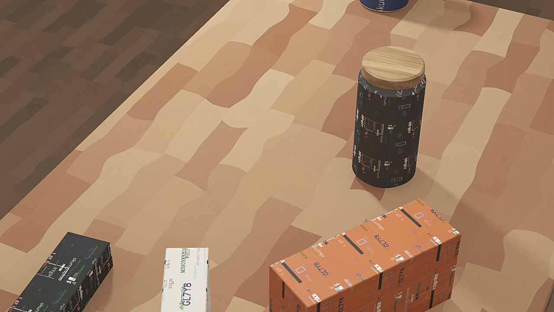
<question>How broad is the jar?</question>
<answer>Approx. 7.2 centimeters</answer>
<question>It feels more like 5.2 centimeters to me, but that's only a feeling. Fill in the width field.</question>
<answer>Approx. 7.2 centimeters</answer>
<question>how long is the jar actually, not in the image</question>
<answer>Approx. 16.1 centimeters</answer>
